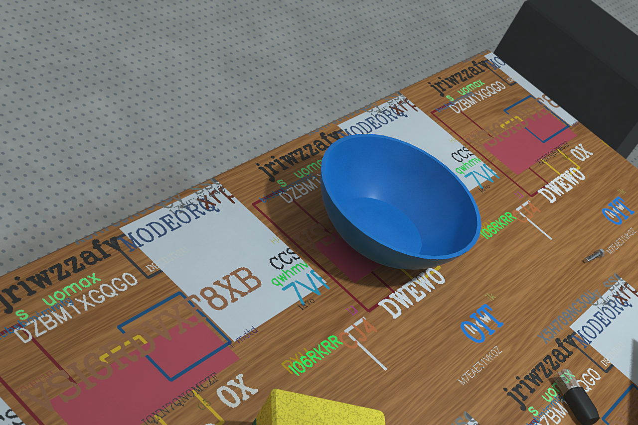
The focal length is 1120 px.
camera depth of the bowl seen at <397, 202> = 81.9 cm
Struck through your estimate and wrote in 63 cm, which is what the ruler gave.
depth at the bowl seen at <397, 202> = 63 cm
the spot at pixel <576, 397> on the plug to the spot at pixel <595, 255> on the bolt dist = 13 cm
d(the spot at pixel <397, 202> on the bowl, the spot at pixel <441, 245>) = 3.9 cm
